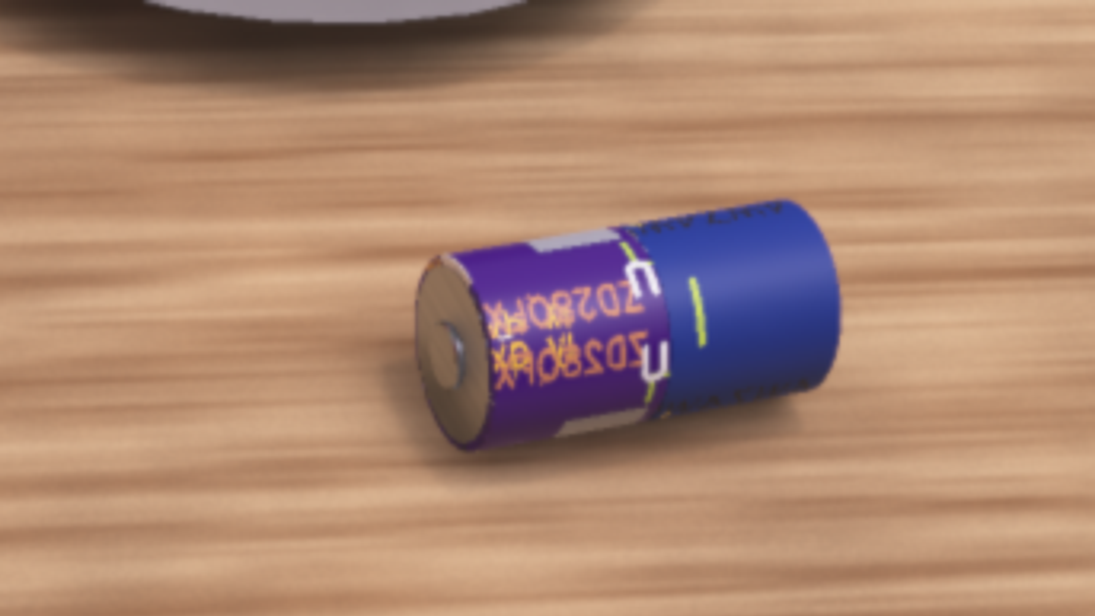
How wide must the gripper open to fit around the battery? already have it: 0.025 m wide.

0.025 m

